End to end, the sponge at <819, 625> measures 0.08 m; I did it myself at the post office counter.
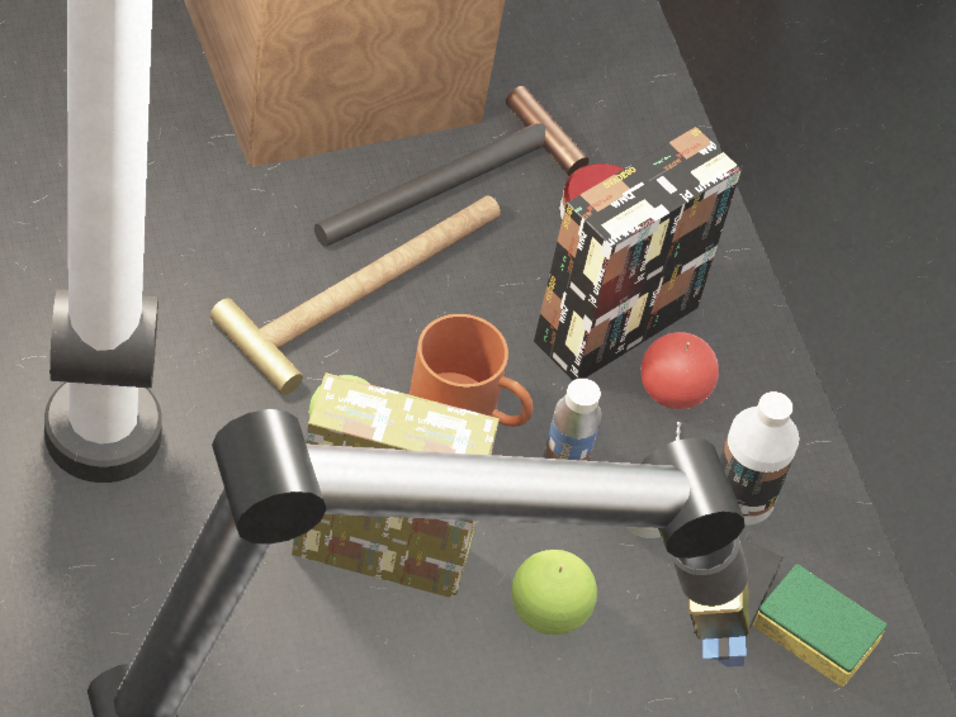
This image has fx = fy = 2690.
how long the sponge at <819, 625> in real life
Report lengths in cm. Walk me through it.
Real size ~ 8.0 cm, as given
There's nothing to calculate: the length is 8.0 cm.
